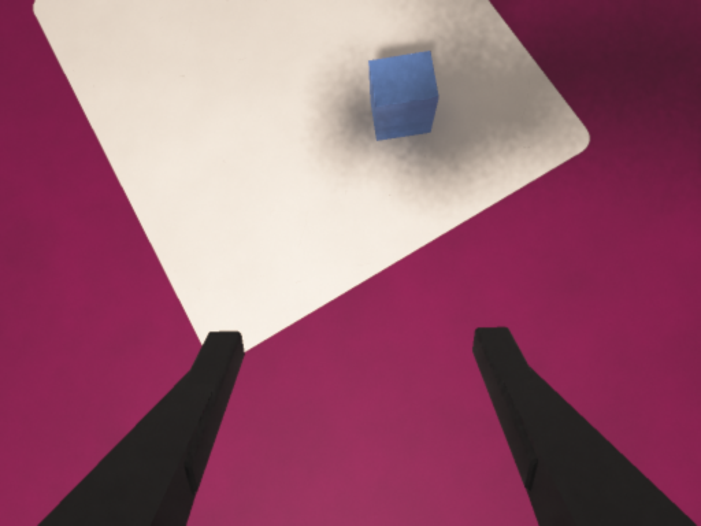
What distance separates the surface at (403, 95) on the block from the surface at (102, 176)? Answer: Measured point to point, the surface at (403, 95) on the block and the surface at (102, 176) are 0.213m apart.
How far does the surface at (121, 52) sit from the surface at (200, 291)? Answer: A string stretched from the surface at (200, 291) to the surface at (121, 52) would measure 0.189m.
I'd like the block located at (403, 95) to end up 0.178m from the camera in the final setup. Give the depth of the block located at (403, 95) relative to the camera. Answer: The camera sees the block located at (403, 95) at a depth of 0.252m.
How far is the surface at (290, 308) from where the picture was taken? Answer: In camera coordinates, the surface at (290, 308) has a depth of 0.281m.
